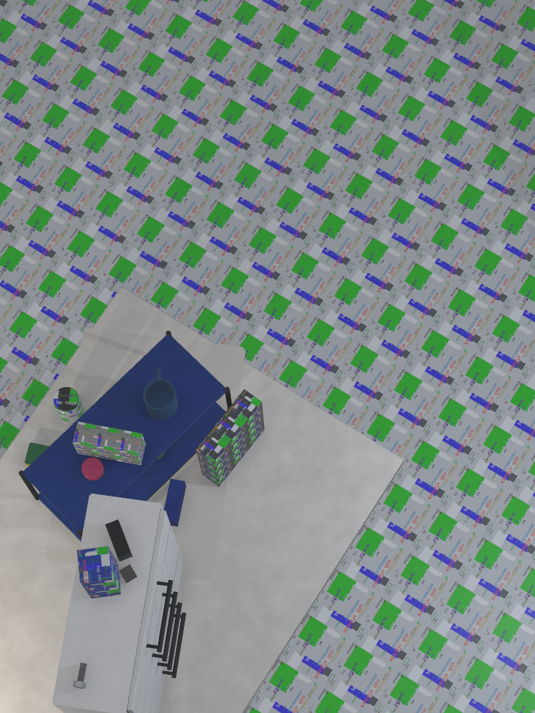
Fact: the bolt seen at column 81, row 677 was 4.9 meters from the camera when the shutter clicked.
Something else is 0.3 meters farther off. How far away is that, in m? 5.2 meters
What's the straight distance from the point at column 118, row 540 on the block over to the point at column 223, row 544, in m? 0.88 meters
